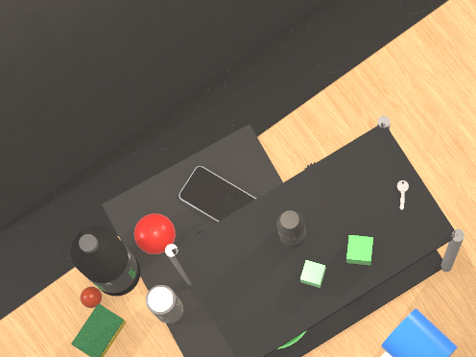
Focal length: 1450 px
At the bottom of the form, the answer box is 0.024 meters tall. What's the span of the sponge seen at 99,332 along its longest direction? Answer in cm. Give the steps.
Depth ≈ 266.7 cm
Endpoints: (85, 352), (112, 311)
Span in pixels = sqrt((112 - 85)^2 + (352 - 311)^2) = 49 px
Actual span = depth * span in pixels / focal length = 266.7 * 49 / 1450 = 9.0 cm
